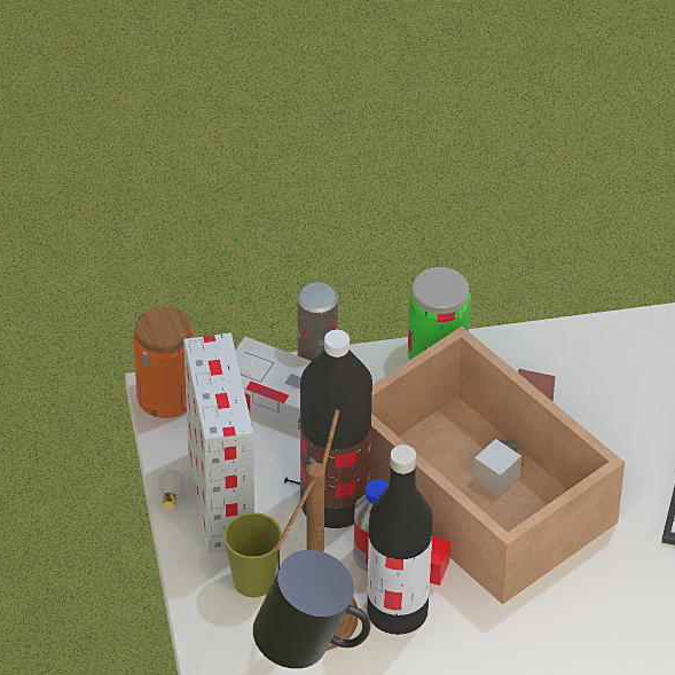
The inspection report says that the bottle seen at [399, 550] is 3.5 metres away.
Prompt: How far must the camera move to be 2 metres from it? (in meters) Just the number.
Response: 1.5

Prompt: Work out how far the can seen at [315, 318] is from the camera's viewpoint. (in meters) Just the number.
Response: 3.78

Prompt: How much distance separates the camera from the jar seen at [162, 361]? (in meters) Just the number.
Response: 3.74

